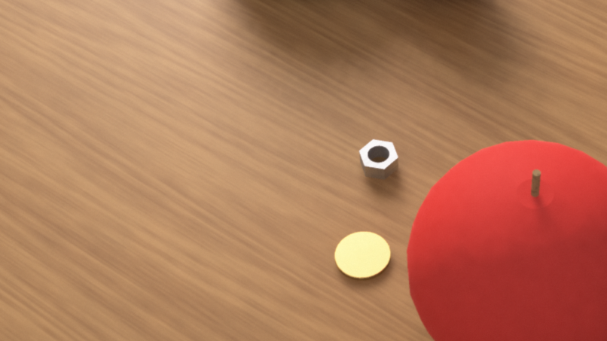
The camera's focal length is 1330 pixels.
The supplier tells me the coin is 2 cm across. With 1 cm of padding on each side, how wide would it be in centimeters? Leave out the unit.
4
